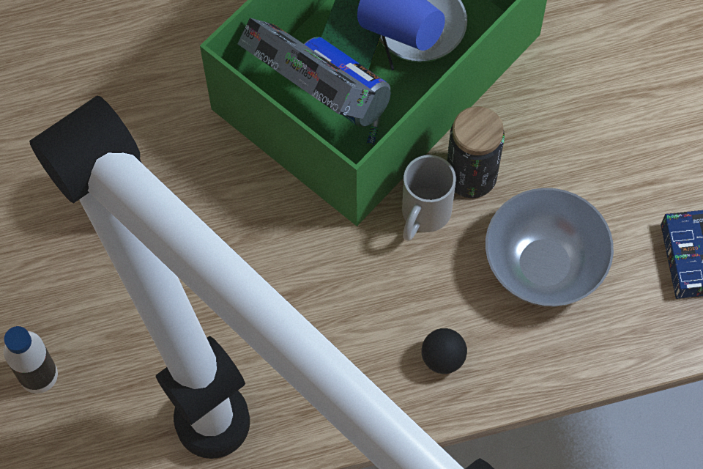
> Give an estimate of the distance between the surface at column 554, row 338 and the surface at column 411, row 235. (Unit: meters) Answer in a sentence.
I get 0.22m.
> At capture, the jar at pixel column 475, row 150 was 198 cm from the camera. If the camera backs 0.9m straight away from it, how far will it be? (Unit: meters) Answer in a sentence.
It works out to 2.88m.
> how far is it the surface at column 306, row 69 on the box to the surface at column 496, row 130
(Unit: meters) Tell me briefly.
0.25m
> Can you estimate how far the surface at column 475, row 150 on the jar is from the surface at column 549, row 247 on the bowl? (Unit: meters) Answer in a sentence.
I get 0.18m.
